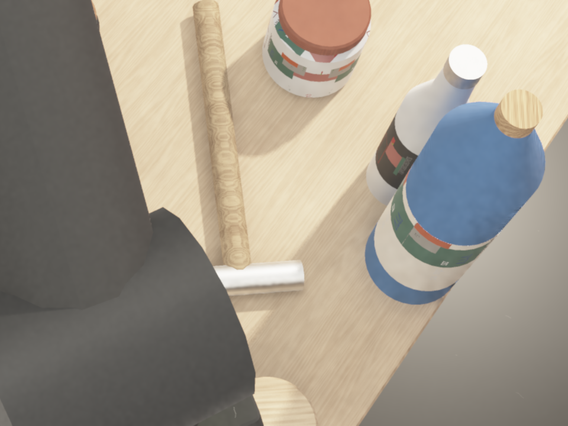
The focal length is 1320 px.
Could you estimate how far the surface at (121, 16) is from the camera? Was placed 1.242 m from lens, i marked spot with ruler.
1.242 m, going by the figure you gave.
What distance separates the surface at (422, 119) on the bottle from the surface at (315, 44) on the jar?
Straight line: 0.138 m.
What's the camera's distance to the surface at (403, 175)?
It's 1.149 m away.
